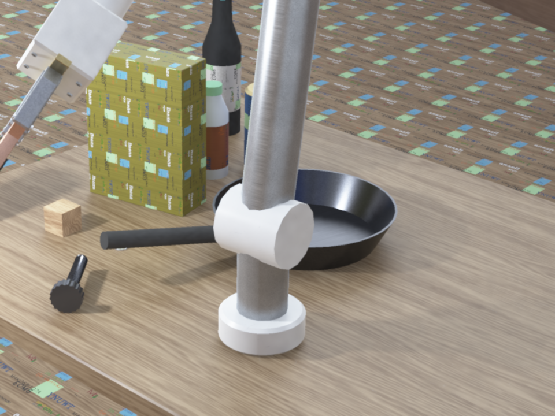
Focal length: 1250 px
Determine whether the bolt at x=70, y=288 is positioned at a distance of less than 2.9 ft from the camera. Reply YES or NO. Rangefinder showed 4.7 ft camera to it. NO
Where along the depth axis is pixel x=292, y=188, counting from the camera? 4.4 ft
